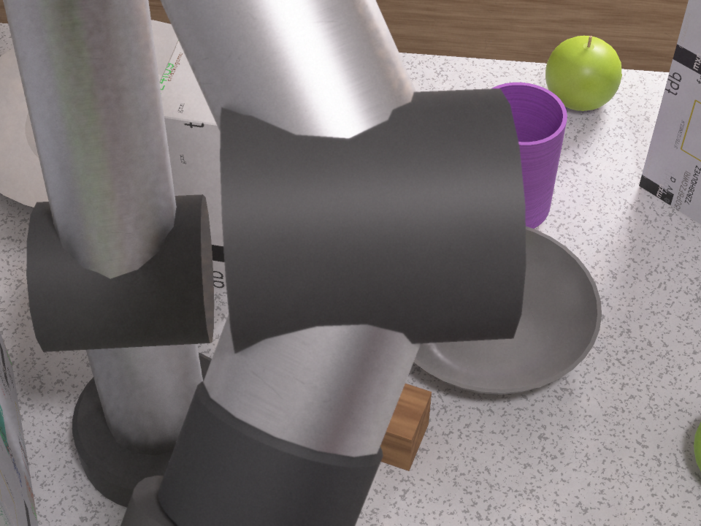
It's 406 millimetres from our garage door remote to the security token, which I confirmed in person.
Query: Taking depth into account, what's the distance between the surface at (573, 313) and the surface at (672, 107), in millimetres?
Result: 170mm
